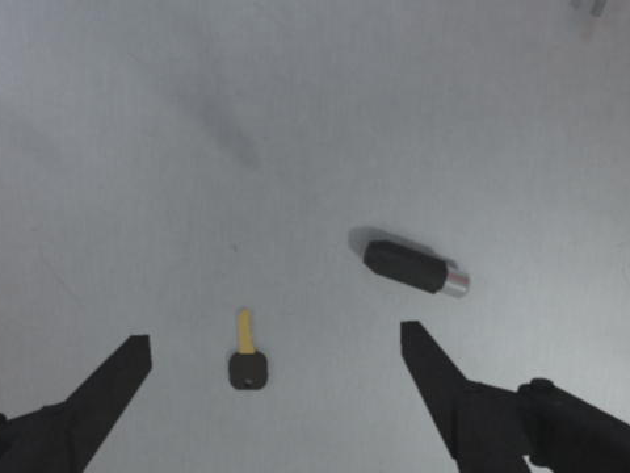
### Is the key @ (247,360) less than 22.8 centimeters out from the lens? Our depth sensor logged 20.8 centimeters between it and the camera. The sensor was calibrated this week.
yep

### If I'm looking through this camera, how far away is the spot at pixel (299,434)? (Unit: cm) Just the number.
21.6

